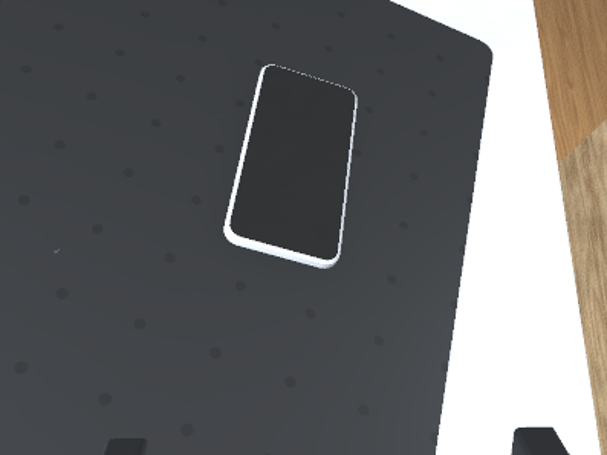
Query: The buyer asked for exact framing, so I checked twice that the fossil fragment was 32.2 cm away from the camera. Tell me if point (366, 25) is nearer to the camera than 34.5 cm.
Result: no
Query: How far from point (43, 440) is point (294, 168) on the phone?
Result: 20.7 cm
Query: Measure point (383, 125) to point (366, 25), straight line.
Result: 10 cm
